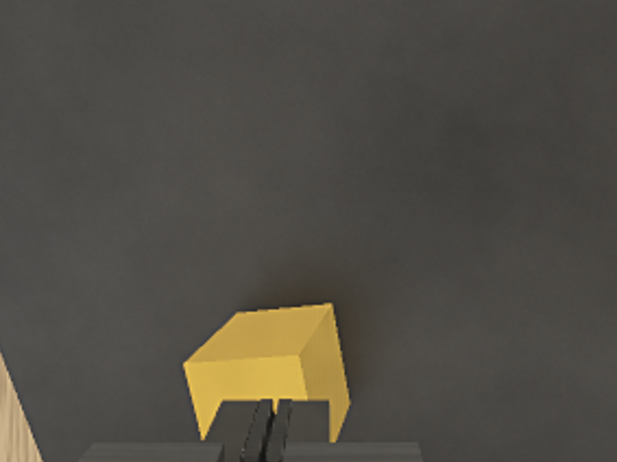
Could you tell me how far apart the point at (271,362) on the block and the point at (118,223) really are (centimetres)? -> 9.1
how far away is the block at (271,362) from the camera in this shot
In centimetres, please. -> 17.1
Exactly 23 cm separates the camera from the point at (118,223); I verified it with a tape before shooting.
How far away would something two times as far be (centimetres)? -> 46
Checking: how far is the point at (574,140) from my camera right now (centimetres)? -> 18.4
